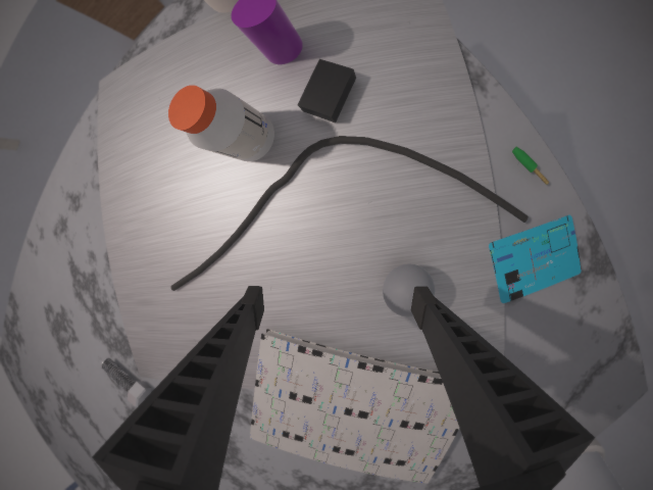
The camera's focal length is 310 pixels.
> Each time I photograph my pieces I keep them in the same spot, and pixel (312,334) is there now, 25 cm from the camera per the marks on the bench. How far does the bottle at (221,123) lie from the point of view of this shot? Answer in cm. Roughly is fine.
17 cm from the camera.
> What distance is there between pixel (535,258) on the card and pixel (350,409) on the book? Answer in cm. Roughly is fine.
It comes to 20 cm.
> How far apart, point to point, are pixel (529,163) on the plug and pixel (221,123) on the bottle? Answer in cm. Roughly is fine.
It comes to 22 cm.
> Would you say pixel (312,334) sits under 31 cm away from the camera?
yes
